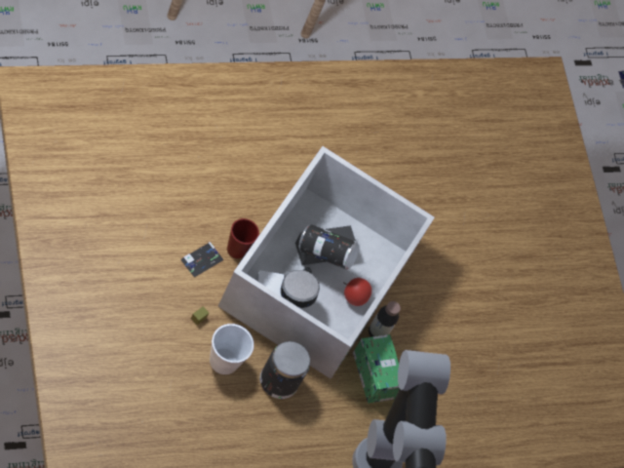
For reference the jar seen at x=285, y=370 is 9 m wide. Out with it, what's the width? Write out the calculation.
9 m can't be right, so I'll go by the picture.
Distance from the camera ≈ 464.2 cm
Endpoints: (267, 360), (302, 379)
Apparent span = √((302 − 267)² + (379 − 360)²) = 40 px
Focal length ≈ 2150 px
Actual span = distance from the camera × apparent span ÷ focal length = 464.2 × 40 ÷ 2150 = 8.6 cm
